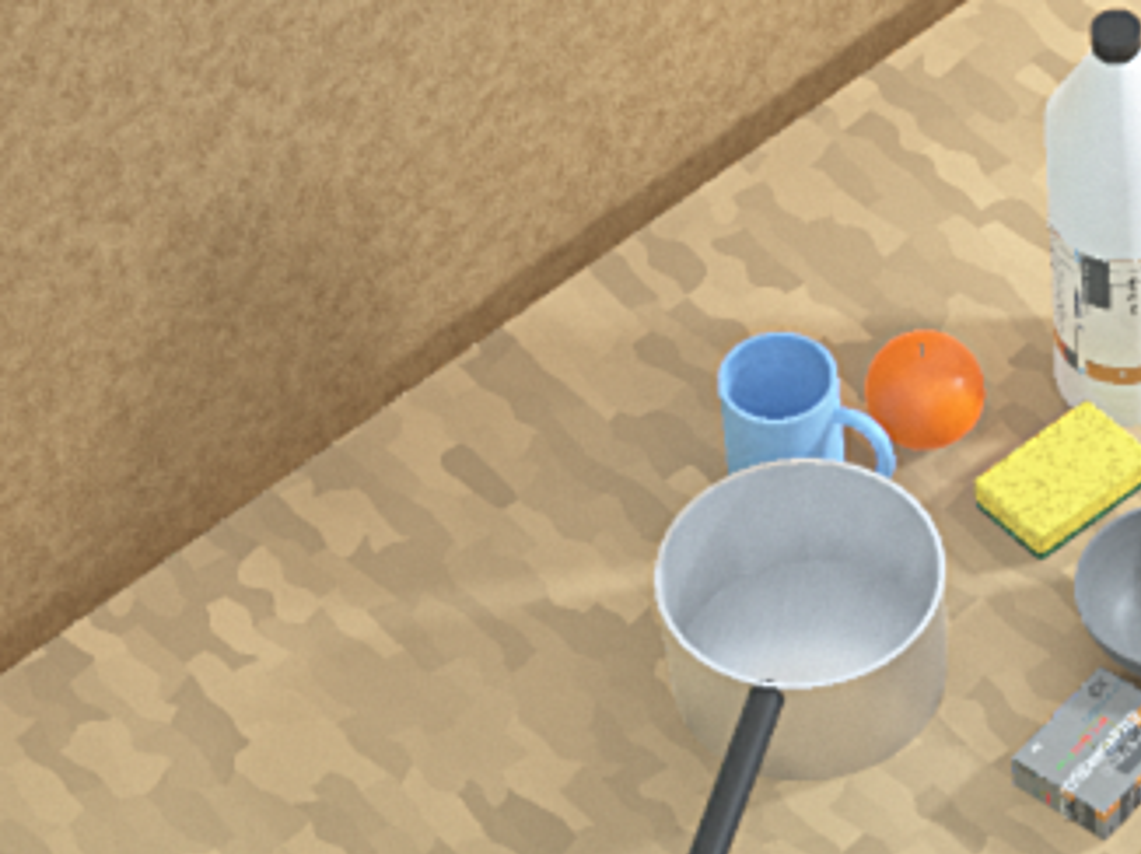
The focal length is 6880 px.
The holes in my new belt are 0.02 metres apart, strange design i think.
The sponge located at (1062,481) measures 0.07 metres across.
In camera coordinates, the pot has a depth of 4.11 metres.
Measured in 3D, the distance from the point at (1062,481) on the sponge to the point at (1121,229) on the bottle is 0.17 metres.
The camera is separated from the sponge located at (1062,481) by 4.15 metres.
